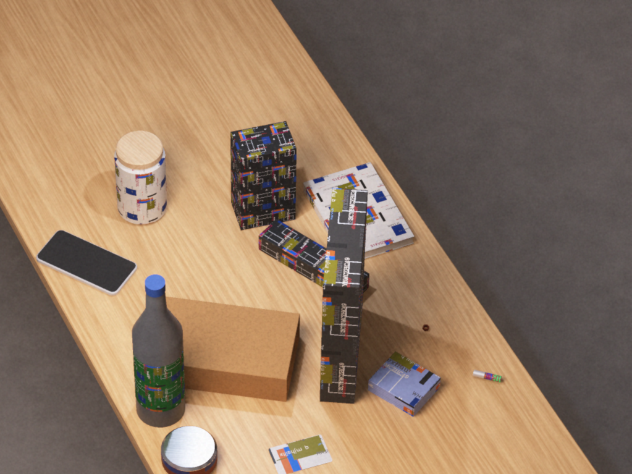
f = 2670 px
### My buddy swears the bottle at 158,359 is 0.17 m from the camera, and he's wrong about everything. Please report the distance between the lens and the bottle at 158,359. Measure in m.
3.96 m

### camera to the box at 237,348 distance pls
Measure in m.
4.11 m

